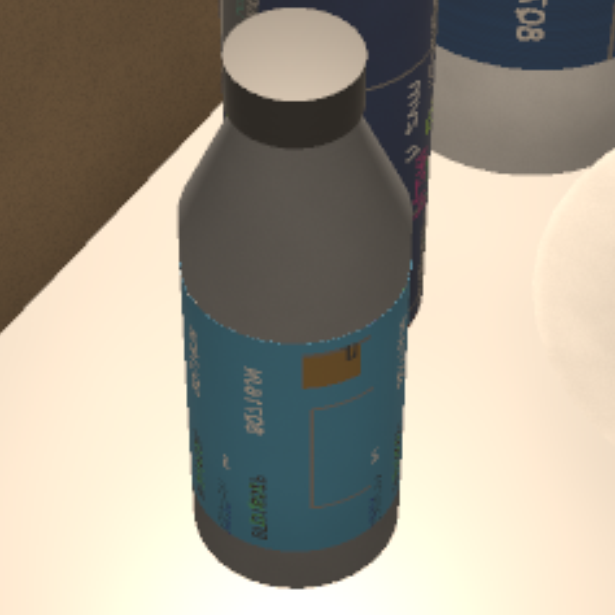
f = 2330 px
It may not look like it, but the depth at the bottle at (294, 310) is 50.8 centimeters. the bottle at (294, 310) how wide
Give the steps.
Depth: about 50.8 cm (from the question)
Edges: (182, 298), (408, 298)
Size in pixels = 408 - 182 = 226 px
Physical size = depth * size in pixels / focal length = 50.8 * 226 / 2330 = 4.9 cm
